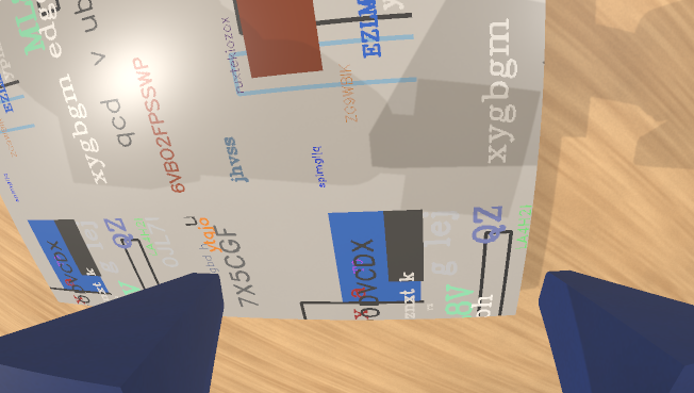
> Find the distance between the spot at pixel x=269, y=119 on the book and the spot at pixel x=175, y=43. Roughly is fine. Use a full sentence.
In the real scene, the spot at pixel x=269, y=119 on the book and the spot at pixel x=175, y=43 are separated by 3cm, point to point.
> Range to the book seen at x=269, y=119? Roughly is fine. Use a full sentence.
The depth at the book seen at x=269, y=119 is 12cm.
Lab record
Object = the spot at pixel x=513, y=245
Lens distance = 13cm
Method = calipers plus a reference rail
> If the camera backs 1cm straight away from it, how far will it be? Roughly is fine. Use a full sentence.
That comes to 14cm.
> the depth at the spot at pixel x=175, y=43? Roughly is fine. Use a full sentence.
The z-distance from the camera to the spot at pixel x=175, y=43 is 11cm.
